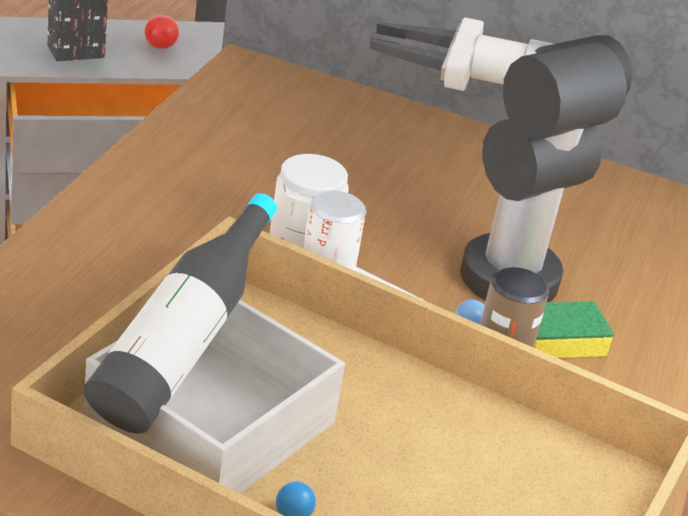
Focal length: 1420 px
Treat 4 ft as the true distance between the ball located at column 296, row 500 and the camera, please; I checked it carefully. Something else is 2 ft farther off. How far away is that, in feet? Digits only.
6
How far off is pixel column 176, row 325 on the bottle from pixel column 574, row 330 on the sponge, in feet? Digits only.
1.5
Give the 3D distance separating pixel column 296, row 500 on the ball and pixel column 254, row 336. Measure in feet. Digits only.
0.7
